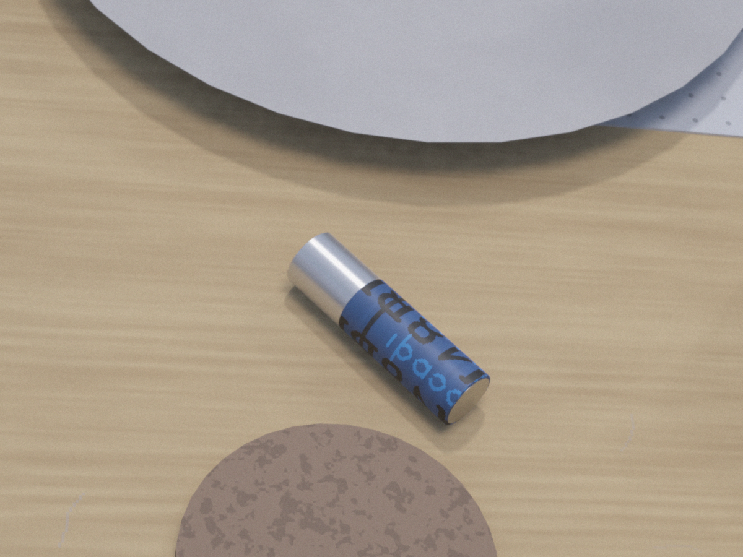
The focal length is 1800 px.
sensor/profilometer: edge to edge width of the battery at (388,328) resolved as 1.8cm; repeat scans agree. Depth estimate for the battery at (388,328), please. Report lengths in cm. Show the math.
True size ≈ 1.8 cm (given)
Edge pixels: (366, 351), (408, 303)
Size in pixels = sqrt((408 - 366)^2 + (351 - 303)^2) = 64 px
Distance from the camera = focal length * true size / size in pixels = 1800 * 1.8 / 64 = 50.6 cm
